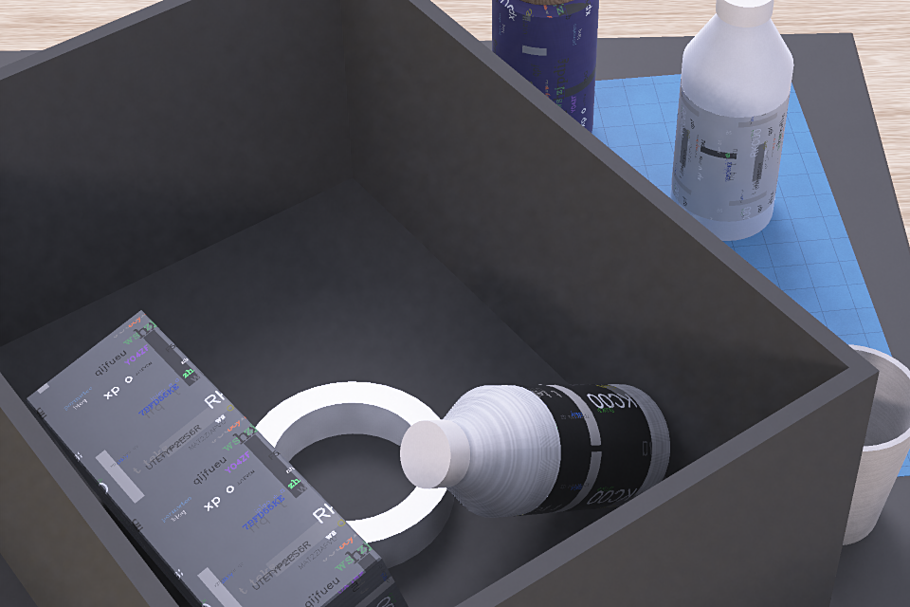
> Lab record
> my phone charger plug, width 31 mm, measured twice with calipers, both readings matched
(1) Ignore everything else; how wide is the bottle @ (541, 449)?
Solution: 58 mm
